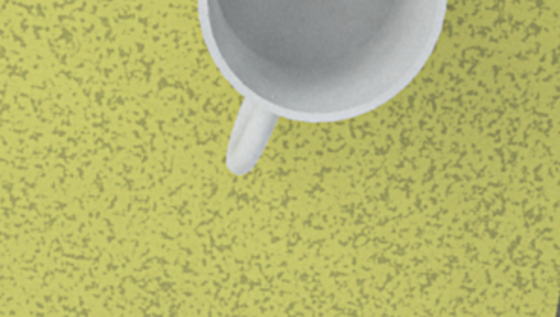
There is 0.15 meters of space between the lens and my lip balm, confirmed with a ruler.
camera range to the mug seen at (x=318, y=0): 0.37 meters
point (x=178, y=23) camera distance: 0.38 meters
